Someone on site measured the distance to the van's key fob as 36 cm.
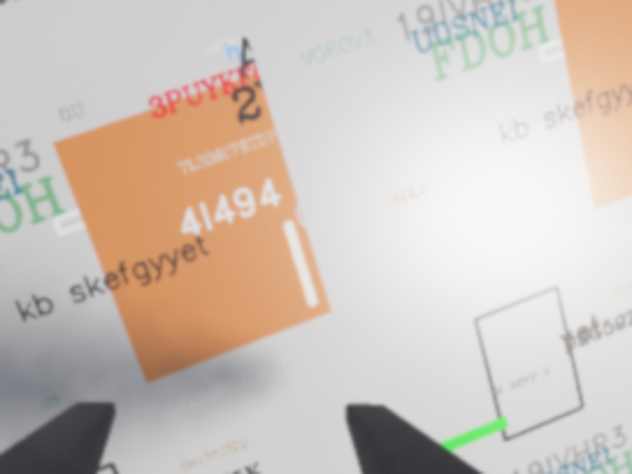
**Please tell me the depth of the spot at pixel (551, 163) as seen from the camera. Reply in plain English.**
The distance between the lens and the spot at pixel (551, 163) is 16 cm.

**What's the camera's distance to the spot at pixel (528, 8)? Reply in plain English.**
The spot at pixel (528, 8) sits 16 cm from the camera.

